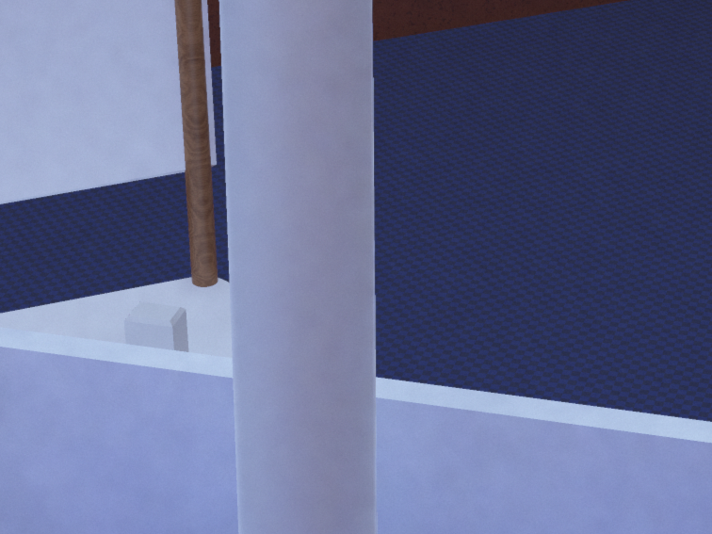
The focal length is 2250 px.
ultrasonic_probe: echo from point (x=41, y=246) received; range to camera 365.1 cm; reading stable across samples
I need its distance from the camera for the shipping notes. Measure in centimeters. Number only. 365.1
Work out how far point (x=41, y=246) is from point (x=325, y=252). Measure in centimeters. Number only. 271.2
